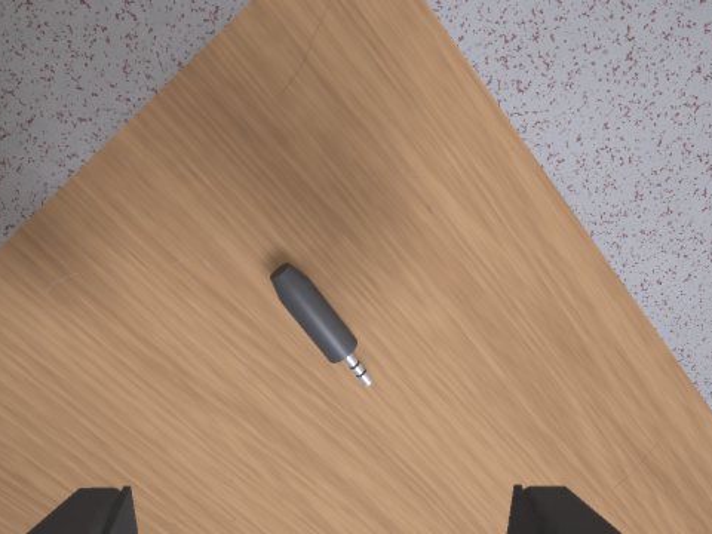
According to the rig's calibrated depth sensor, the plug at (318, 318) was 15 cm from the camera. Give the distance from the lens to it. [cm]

15 cm.

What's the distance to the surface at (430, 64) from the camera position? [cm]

13.8 cm.

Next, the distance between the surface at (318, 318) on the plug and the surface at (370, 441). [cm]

5.5 cm.

